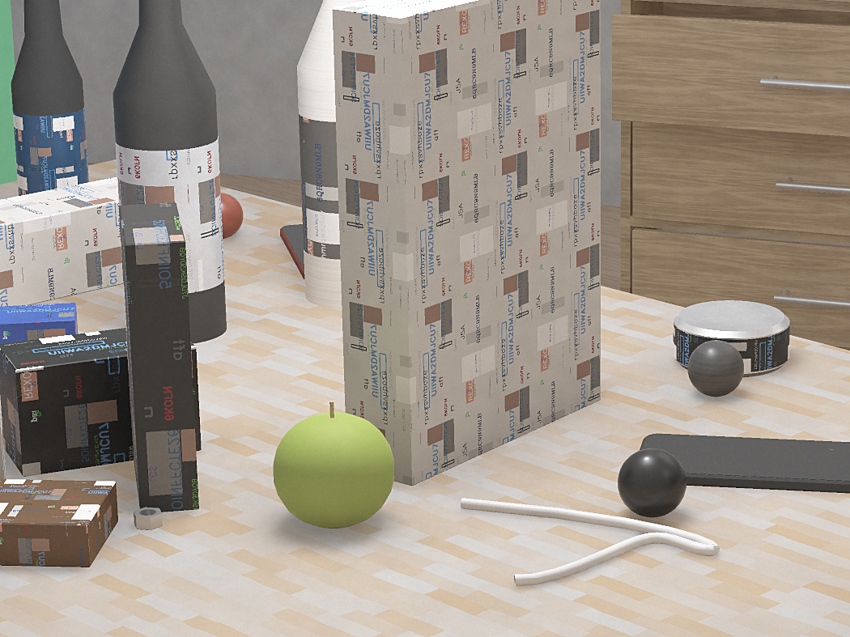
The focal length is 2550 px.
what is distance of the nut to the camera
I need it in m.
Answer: I'd estimate 1.56 m.
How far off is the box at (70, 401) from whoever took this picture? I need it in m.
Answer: Maybe 1.65 m.
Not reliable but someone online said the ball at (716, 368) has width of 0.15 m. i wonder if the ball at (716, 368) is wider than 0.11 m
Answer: no
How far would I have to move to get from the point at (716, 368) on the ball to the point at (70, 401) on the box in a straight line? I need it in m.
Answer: It comes to 0.44 m.
